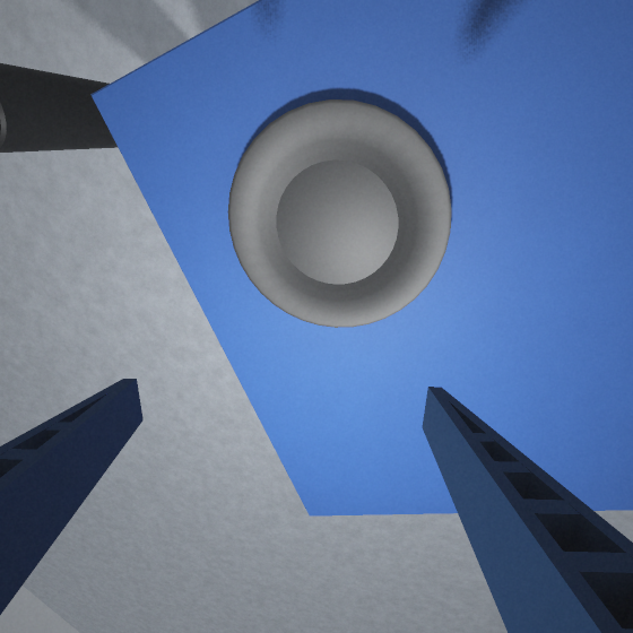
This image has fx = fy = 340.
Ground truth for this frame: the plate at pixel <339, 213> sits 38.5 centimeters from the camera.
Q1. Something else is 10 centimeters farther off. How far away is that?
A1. 48.5 centimeters

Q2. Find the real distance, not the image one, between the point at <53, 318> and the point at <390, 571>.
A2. Approximately 267 centimeters

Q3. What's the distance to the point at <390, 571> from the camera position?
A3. Approximately 234.2 centimeters

